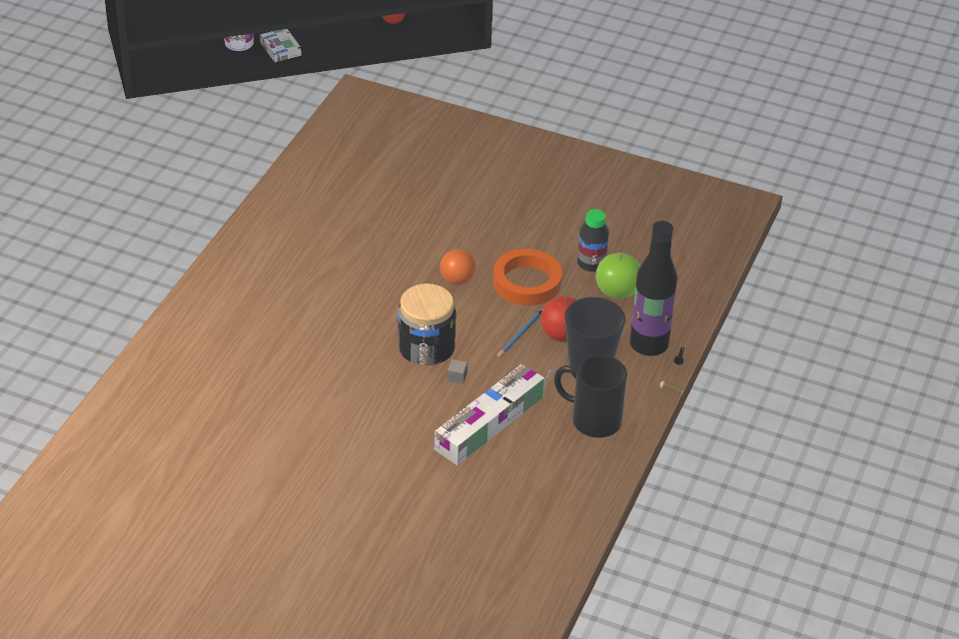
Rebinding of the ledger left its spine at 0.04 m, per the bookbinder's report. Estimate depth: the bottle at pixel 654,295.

Around 3.04 m

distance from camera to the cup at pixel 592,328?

Around 3.09 m

